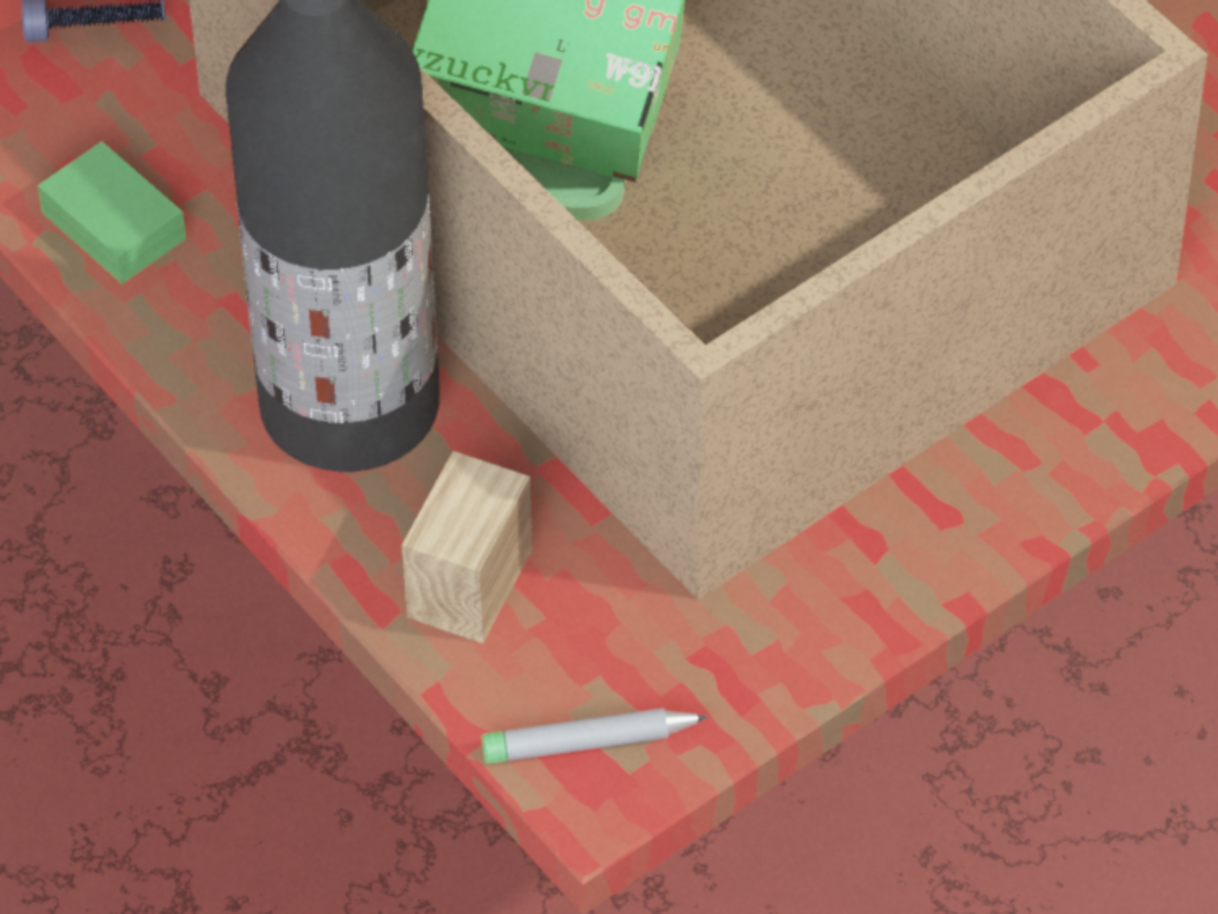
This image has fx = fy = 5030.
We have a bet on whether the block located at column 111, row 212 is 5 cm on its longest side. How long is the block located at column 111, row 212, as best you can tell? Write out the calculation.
Depth ≈ 248.4 cm
Opposite edges: (63, 169), (159, 254)
Size in pixels = √((159 − 63)² + (254 − 169)²) = 128 px
True size = depth × size in pixels / focal length = 248.4 × 128 / 5030 = 6.3 cm
